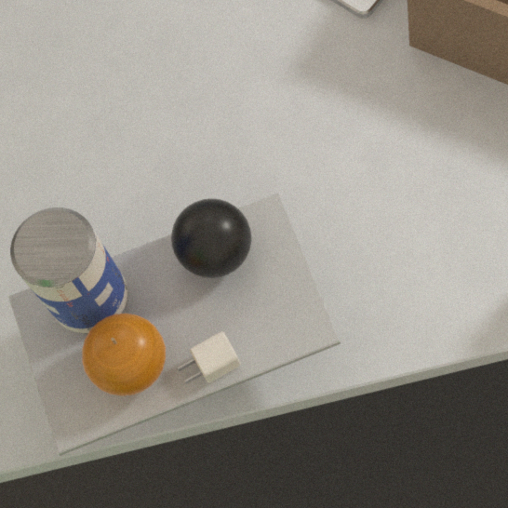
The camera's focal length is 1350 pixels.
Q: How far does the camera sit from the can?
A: 103.2 cm
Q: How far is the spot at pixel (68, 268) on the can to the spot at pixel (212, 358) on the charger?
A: 14.4 cm
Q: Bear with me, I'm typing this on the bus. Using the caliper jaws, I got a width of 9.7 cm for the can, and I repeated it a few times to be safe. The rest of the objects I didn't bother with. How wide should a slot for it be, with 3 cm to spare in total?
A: 12.7 cm
